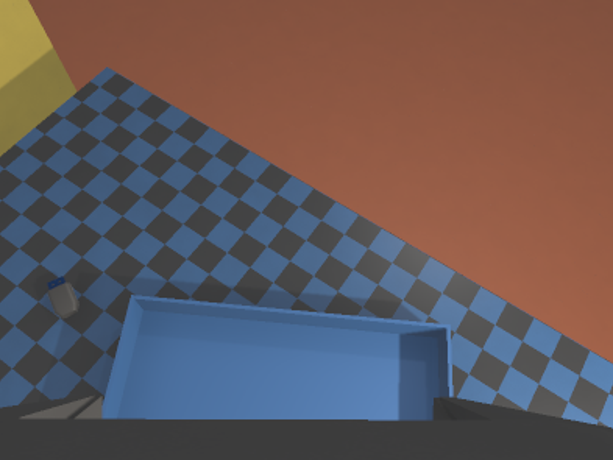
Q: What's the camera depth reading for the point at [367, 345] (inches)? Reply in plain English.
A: About 16.5 inches from the camera.
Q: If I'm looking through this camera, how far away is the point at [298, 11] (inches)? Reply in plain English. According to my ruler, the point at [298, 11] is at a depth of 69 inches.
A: 69 inches, going by the figure you gave.
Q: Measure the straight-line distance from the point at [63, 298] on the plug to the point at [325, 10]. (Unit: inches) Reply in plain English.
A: It comes to 62.5 inches.
